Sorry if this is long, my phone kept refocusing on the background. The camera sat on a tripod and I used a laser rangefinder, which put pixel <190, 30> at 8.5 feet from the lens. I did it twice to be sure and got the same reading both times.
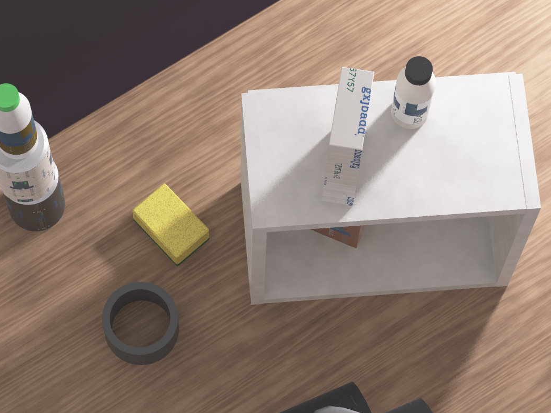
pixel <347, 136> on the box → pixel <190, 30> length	3.3 feet
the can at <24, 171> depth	5.9 feet
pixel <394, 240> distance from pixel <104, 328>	1 foot
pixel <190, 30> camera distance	8.5 feet
